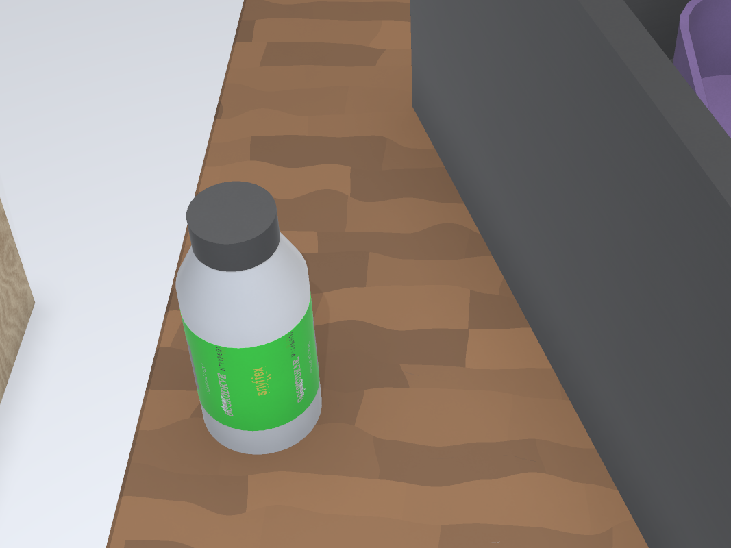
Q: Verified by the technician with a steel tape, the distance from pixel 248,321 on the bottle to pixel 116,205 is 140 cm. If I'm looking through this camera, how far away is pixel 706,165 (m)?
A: 0.46 m from the camera.
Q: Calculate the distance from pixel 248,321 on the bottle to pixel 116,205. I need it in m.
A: From what you told me, 1.4 m.
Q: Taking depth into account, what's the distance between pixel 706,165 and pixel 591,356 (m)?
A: I get 0.179 m.
